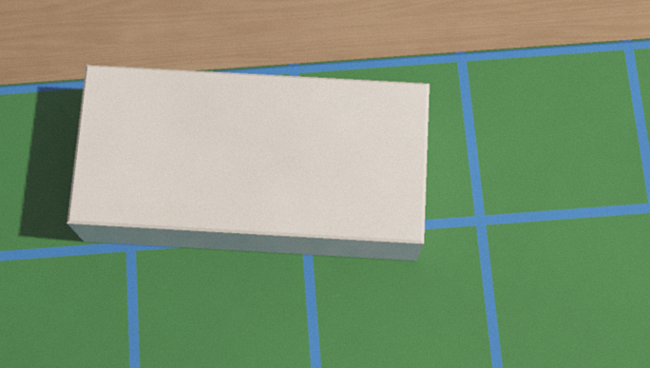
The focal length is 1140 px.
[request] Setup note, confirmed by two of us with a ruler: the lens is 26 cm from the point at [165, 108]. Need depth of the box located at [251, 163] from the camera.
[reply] 25.7 cm
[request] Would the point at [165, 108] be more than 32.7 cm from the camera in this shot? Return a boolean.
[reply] false
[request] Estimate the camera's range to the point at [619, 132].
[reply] 28.1 cm
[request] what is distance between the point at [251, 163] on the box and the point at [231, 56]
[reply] 70.4 cm
